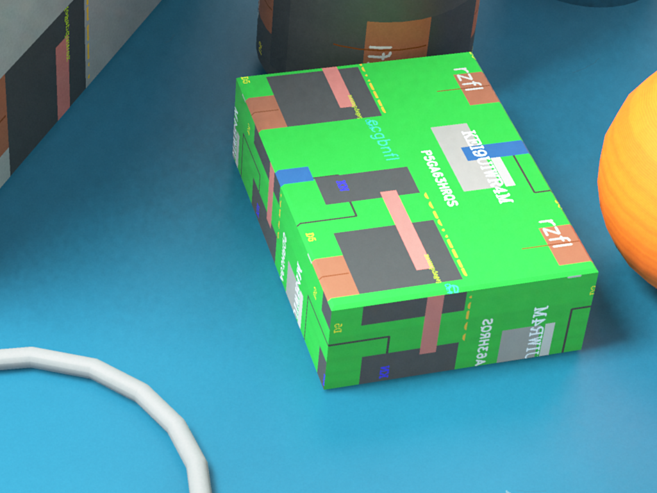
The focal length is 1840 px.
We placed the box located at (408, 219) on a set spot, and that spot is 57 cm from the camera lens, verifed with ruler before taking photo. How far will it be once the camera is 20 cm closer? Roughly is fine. 37 cm
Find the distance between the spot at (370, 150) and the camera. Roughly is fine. around 59 cm
